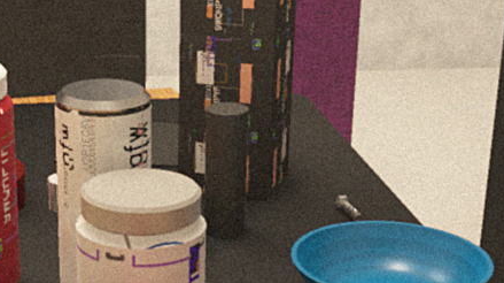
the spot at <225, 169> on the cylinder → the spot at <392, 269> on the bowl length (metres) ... 0.128
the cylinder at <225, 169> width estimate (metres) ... 0.027
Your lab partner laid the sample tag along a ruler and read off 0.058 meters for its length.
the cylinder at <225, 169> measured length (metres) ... 0.09
